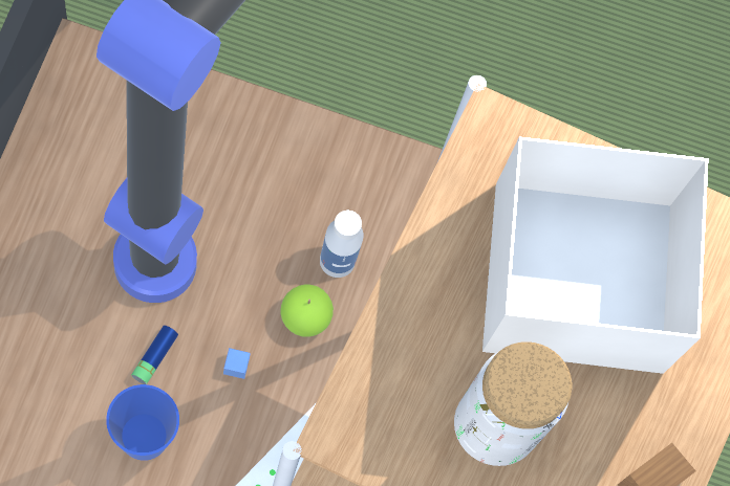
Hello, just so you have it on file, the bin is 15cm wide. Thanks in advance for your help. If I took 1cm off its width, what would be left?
14cm
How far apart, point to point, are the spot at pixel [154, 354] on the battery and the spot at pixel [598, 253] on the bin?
Around 70cm
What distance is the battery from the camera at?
Around 186cm
